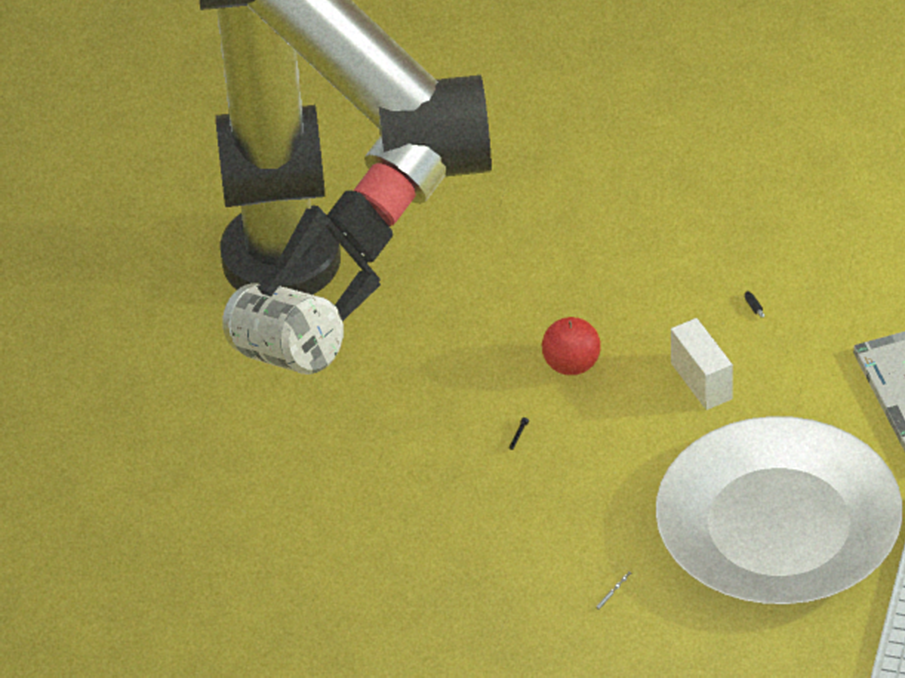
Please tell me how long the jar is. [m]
Roughly 0.12 m.

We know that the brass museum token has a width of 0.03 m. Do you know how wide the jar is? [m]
Roughly 0.08 m.

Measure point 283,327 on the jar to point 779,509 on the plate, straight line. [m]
Roughly 0.61 m.

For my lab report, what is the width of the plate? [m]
Roughly 0.26 m.

